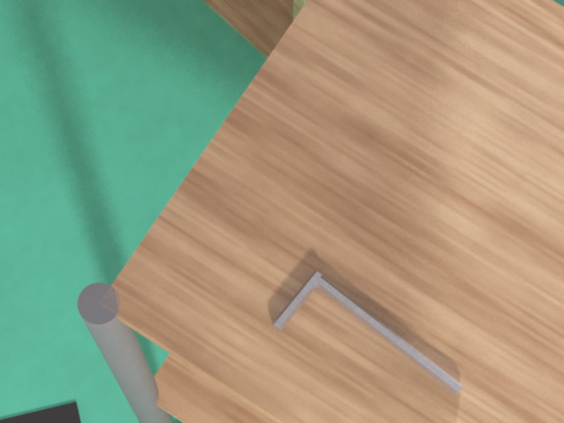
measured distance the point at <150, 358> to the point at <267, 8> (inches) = 11.3
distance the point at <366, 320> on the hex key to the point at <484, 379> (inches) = 2.3
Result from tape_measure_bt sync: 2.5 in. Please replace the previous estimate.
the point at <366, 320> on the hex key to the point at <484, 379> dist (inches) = 2.5
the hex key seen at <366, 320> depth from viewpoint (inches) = 35.5
